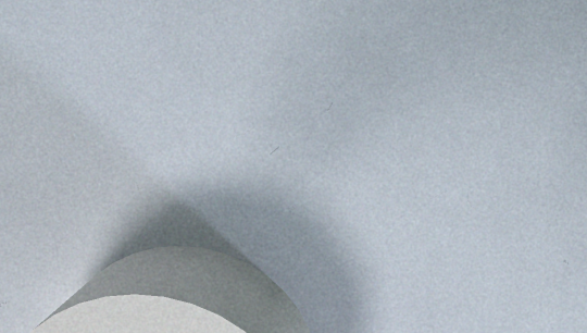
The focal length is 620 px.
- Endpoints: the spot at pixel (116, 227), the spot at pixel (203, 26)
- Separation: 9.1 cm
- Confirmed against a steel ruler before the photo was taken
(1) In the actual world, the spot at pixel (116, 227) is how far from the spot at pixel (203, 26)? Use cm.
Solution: 9.1
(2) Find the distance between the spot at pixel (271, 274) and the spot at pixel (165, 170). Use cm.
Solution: 6.1
